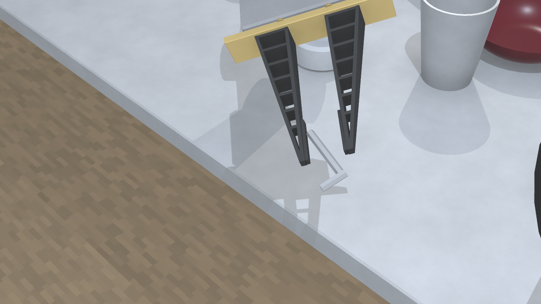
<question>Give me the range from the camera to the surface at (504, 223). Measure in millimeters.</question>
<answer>648 millimeters</answer>
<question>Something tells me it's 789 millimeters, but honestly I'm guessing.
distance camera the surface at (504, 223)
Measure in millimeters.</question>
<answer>648 millimeters</answer>
